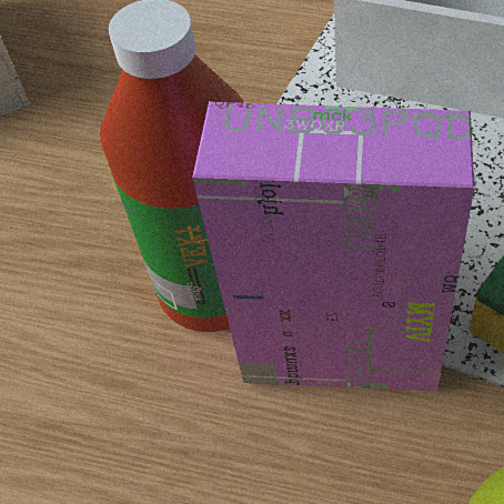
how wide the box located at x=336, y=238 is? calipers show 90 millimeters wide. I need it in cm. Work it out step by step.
Real size ~ 9.0 cm (given)
Answer: 9.0 cm
